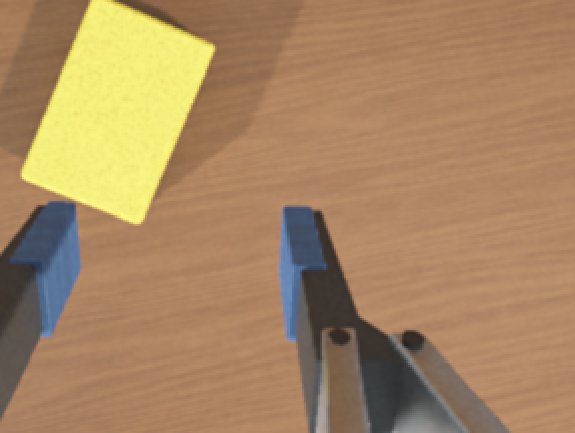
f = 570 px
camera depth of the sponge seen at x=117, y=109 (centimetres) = 29.7
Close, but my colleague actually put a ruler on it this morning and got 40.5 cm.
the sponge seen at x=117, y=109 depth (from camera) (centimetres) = 40.5
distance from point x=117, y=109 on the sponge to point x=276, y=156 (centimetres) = 14.1
